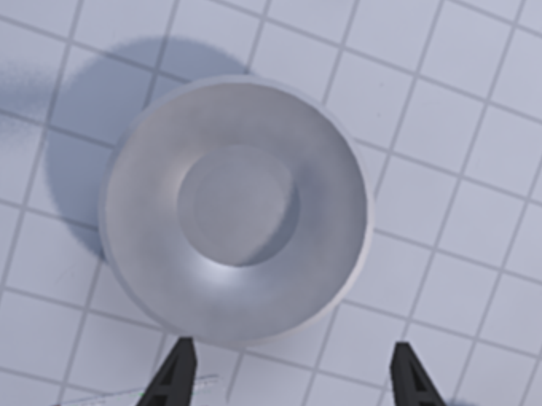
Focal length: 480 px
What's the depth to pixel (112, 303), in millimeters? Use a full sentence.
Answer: Pixel (112, 303) has a depth from the camera of 234 mm.
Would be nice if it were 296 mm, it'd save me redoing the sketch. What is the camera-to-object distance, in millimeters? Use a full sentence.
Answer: The depth of pixel (112, 303) is 234 mm.
